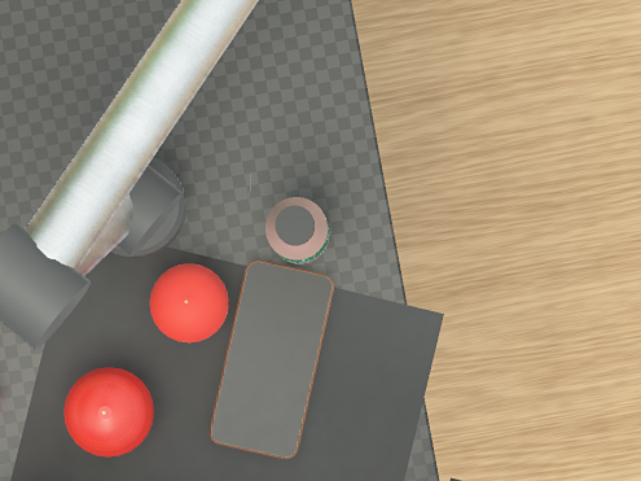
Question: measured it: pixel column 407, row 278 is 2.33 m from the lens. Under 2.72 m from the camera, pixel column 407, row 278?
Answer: Yep.

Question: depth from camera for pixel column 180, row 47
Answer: About 1.6 m.

